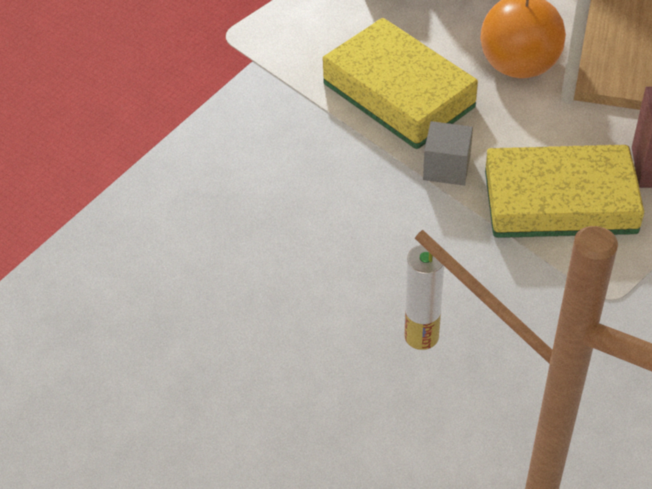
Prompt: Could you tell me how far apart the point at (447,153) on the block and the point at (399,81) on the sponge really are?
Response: 9.1 centimeters

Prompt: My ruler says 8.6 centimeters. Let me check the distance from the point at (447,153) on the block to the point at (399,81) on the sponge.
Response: 8.6 centimeters

